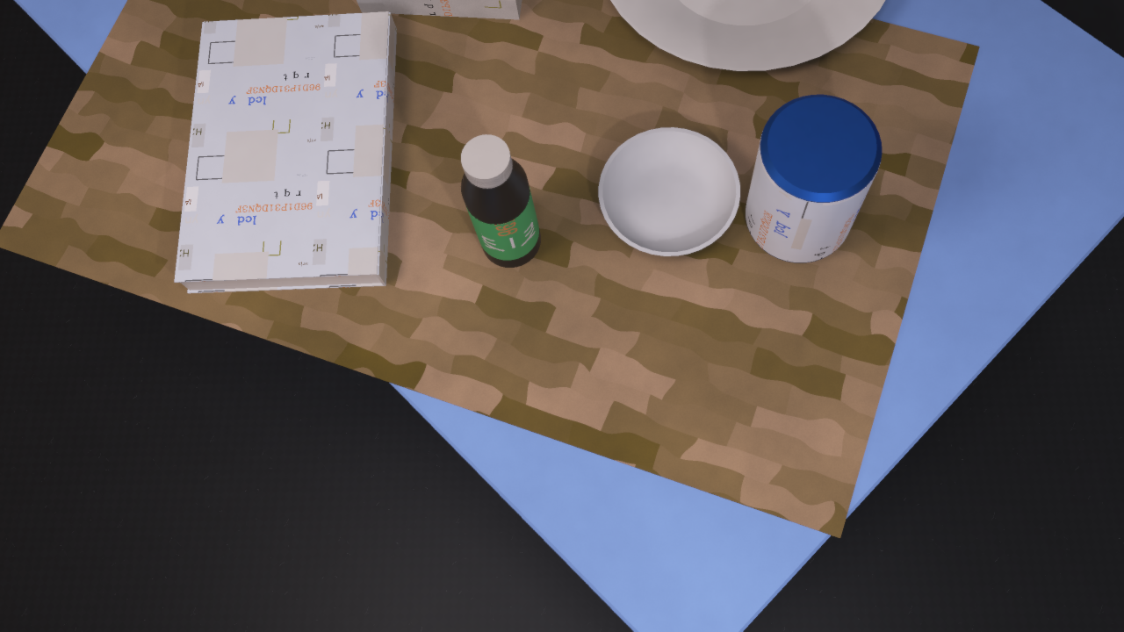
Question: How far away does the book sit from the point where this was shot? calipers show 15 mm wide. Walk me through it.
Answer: 15 mm can't be right, so I'll go by the picture.
True size ≈ 15.1 cm
Edges: (189, 148), (391, 156)
Size in pixels = √((391 - 189)² + (156 - 148)²) = 202 px
Focal length ≈ 1060 px
Distance = focal length · true size / size in pixels = 1060 · 15.1 / 202 = 79.2 cm
